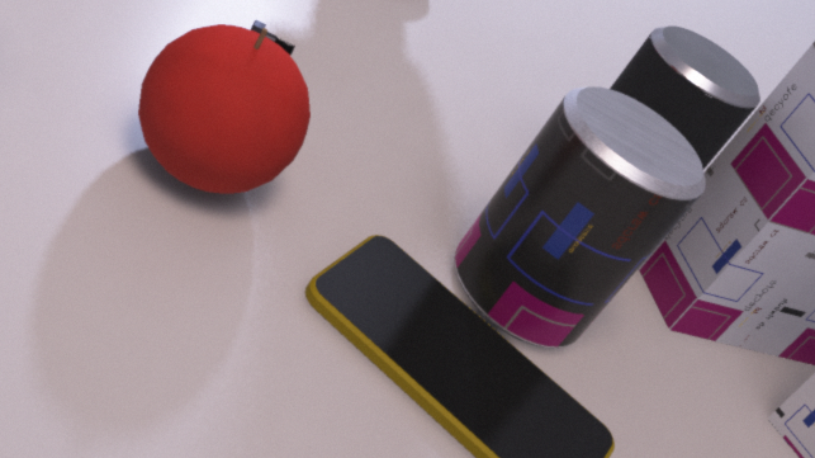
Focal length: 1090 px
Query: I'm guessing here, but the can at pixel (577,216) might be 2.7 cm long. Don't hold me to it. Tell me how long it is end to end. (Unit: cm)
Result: 12.6 cm
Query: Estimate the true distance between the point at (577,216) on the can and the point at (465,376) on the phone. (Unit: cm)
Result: 8.5 cm
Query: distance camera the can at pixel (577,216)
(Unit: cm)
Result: 48 cm
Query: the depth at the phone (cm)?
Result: 47.1 cm
